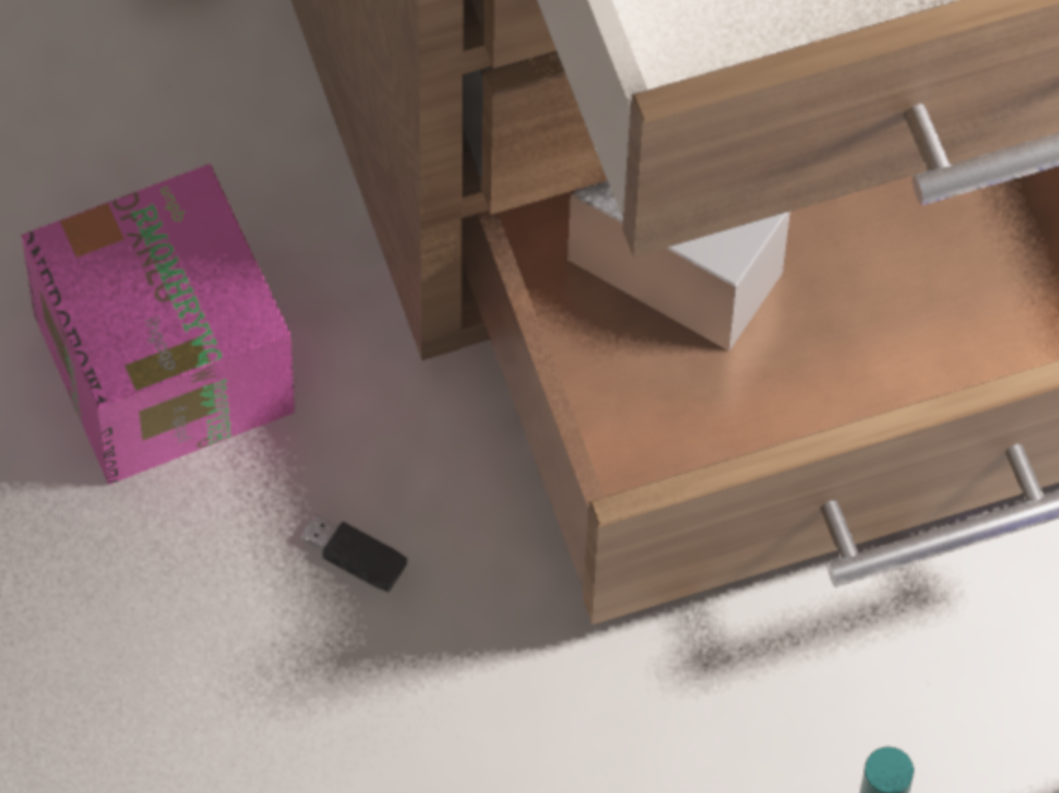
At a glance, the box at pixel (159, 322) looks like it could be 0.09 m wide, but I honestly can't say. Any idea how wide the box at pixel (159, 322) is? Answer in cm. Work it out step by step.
Depth ≈ 216.9 cm
Endpoints: (56, 363), (264, 282)
Span in pixels = √((264 − 56)² + (363 − 282)²) = 223 px
Focal length ≈ 5110 px
Real span = depth × span in pixels ÷ focal length = 216.9 × 223 ÷ 5110 = 9.5 cm
